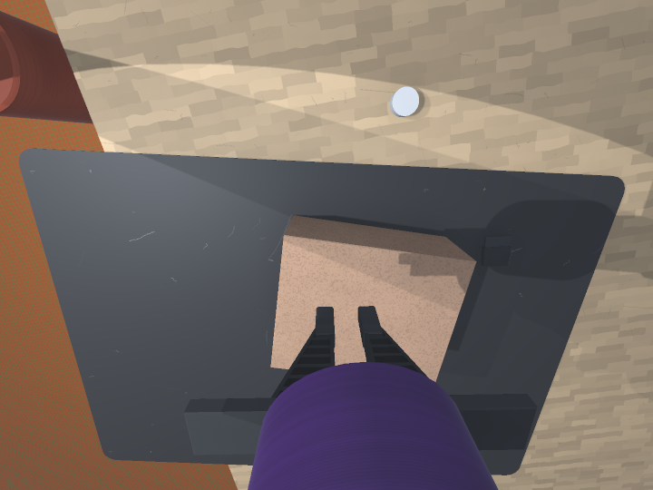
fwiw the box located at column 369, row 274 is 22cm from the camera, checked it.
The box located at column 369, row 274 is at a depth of 22cm.
